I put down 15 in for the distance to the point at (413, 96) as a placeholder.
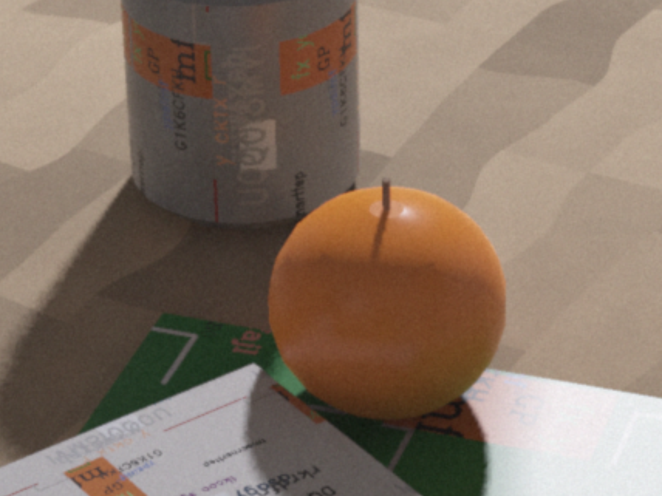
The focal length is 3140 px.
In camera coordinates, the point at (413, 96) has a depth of 44 in.
